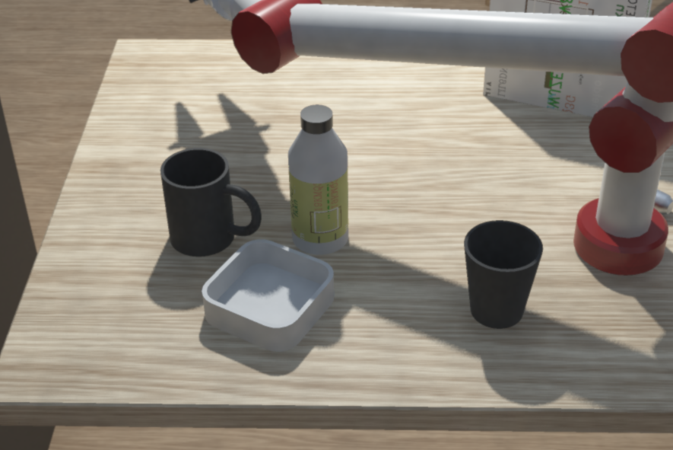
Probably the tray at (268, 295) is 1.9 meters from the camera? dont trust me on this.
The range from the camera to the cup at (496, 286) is 0.959 meters.
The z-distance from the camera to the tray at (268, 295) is 1.036 meters.
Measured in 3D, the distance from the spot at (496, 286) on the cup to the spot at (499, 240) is 0.061 meters.
